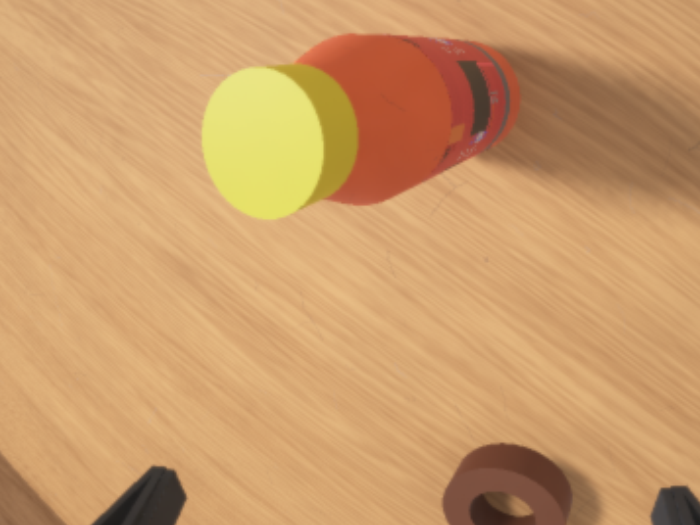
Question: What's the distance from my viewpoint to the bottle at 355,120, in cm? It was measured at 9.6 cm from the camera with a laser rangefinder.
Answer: 9.6 cm

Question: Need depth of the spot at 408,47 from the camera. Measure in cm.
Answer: 11.4 cm

